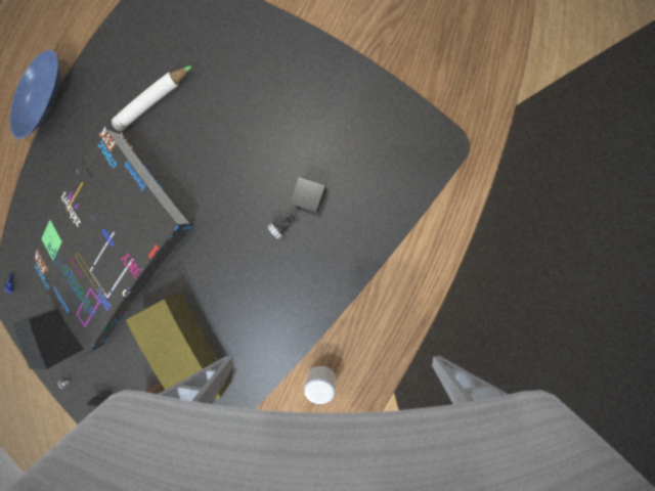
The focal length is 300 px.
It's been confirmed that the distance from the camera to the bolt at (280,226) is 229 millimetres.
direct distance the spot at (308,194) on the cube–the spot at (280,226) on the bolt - 34 millimetres.
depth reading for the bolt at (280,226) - 229 millimetres.
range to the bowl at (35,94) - 237 millimetres.
